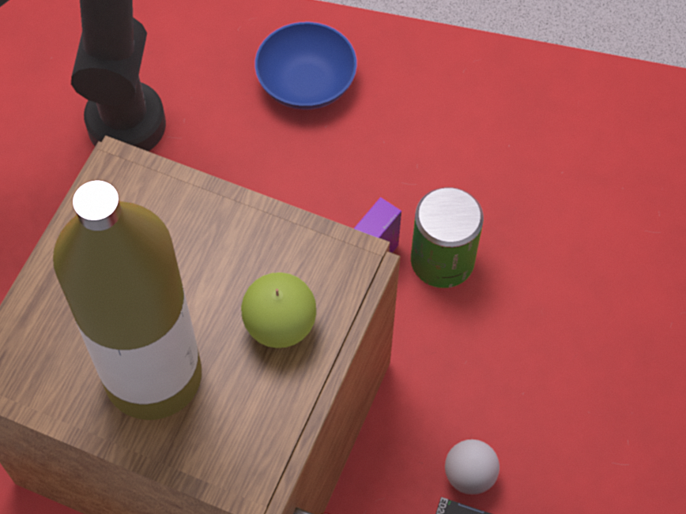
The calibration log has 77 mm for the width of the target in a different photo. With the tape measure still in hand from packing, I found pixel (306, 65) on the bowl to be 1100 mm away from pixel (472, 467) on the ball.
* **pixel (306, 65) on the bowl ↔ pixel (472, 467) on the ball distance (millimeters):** 1100
